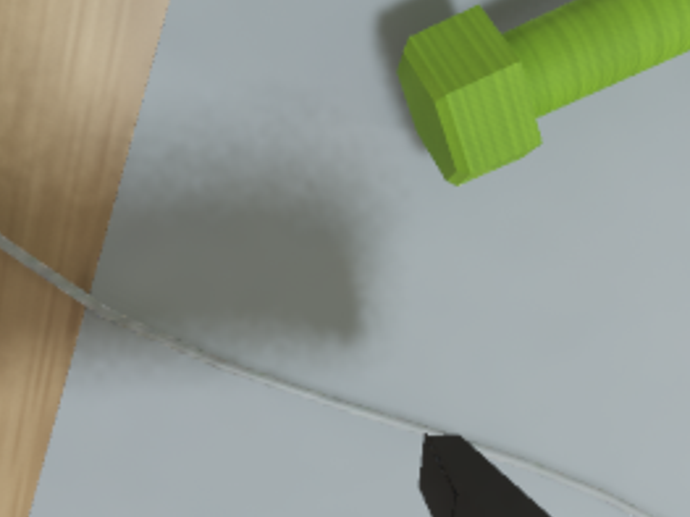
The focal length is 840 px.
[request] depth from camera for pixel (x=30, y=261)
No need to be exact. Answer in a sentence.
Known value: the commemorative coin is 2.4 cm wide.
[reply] It's about 20 cm away.
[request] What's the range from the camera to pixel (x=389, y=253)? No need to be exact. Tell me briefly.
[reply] 22 cm or so.
